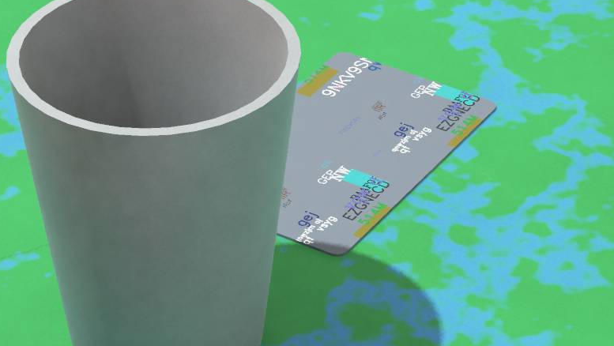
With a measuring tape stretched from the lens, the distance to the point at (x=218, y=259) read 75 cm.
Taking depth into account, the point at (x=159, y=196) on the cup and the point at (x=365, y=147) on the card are 16 cm apart.
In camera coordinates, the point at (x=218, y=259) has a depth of 75 cm.
